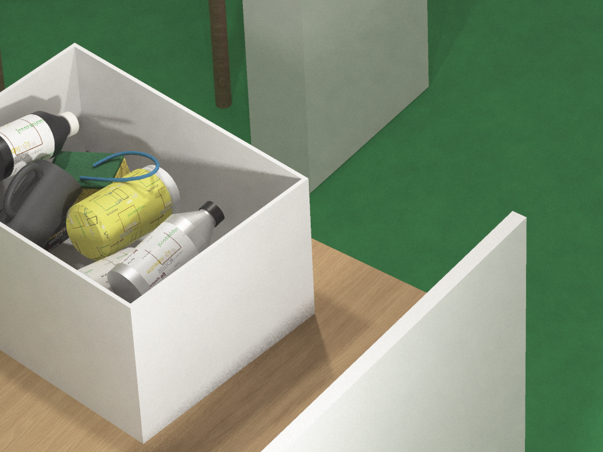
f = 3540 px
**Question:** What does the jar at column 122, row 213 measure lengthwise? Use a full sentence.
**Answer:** The span of the jar at column 122, row 213 along its longest direction is 0.15 m.

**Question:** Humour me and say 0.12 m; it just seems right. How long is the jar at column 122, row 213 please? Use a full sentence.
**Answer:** The span of the jar at column 122, row 213 along its longest direction is 0.15 m.

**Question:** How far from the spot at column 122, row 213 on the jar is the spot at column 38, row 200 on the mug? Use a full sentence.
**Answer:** The segment joining the spot at column 38, row 200 on the mug and the spot at column 122, row 213 on the jar has a length of 0.1 m.

